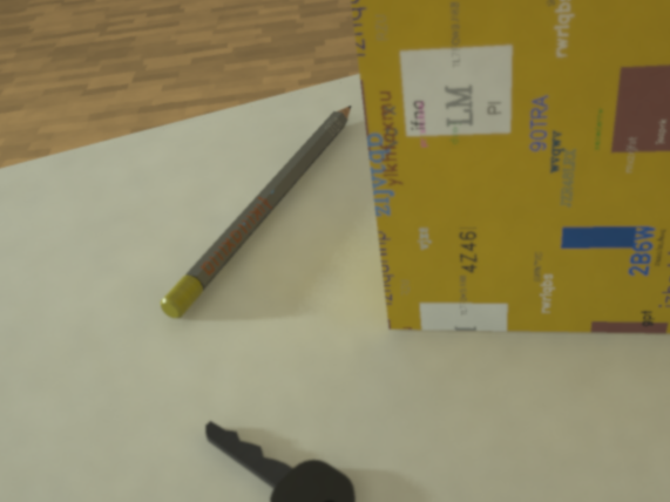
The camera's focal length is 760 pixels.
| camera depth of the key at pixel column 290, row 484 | 19.8cm |
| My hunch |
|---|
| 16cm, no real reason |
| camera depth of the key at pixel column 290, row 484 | 19.8cm |
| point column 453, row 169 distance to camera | 20cm |
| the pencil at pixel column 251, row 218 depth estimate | 28.8cm |
